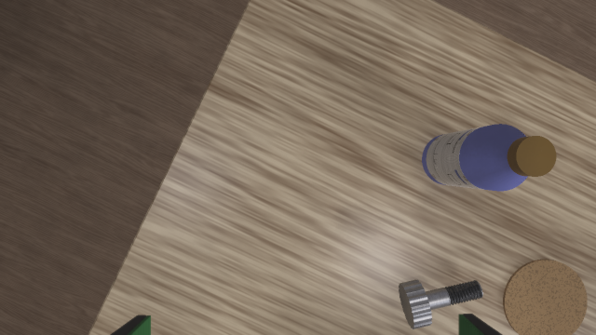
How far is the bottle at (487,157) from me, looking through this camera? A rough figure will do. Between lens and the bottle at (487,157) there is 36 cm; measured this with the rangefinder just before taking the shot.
Depth: 36 cm.

